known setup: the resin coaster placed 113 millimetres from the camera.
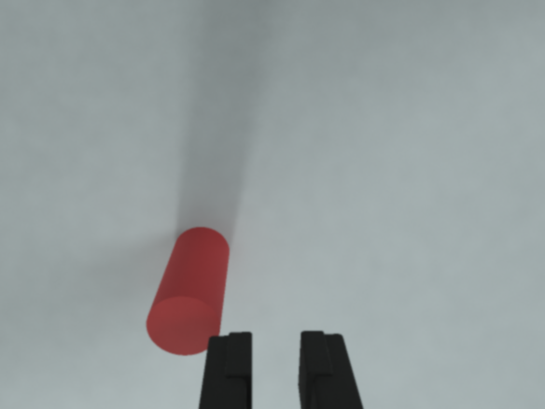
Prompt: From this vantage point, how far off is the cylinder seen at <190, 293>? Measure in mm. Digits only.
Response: 162

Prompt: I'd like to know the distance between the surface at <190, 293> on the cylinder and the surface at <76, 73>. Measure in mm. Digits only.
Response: 109

